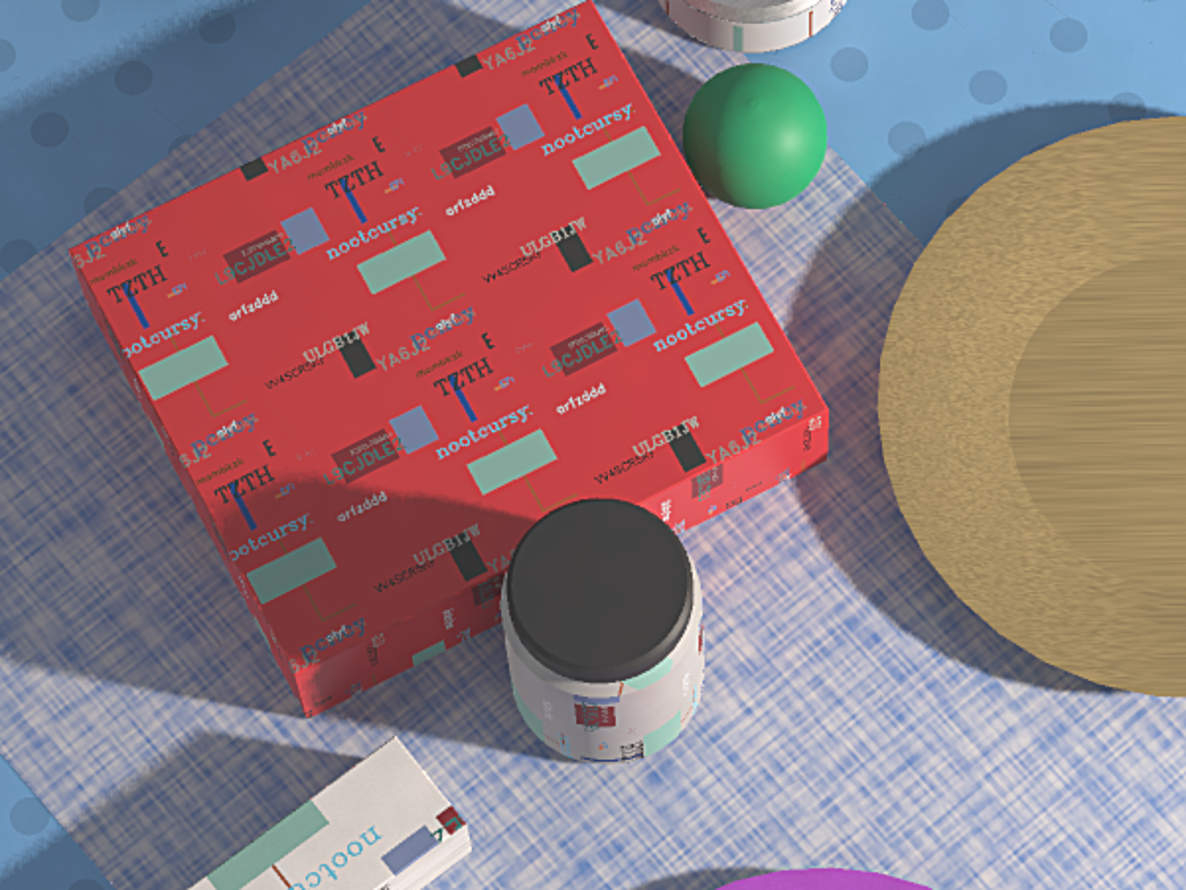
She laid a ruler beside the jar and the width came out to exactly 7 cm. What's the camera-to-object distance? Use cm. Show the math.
True size = 7.0 cm (as stated)
Opposite edges: (506, 634), (701, 626)
Size in pixels = sqrt((701 - 506)^2 + (634 - 626)^2) = 195 px
Focal length ≈ 4790 px
Distance from the camera = focal length * true size / size in pixels = 4790 * 7.0 / 195 = 171.9 cm
